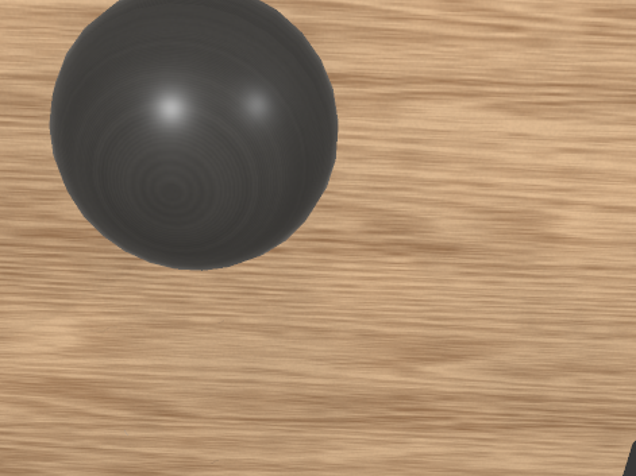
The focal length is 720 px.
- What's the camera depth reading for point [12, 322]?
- 20.7 centimetres
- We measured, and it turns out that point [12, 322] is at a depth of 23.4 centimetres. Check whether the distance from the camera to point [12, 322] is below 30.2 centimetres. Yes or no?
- yes
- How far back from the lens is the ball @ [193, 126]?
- 13.5 centimetres
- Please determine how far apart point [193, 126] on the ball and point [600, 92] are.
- 11.5 centimetres
